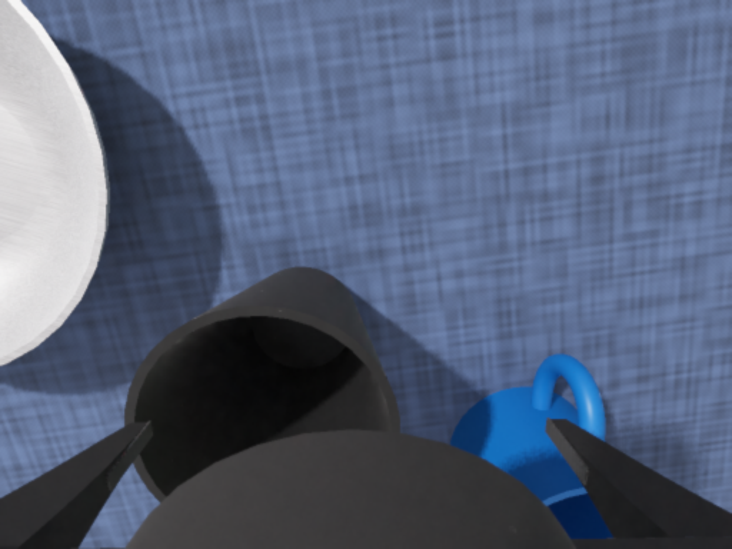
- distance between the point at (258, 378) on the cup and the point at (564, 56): 208 mm.
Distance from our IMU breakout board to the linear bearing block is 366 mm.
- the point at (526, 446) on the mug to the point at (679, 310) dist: 118 mm.
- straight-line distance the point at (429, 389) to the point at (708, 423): 165 mm.
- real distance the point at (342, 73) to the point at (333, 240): 78 mm.
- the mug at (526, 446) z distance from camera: 192 mm.
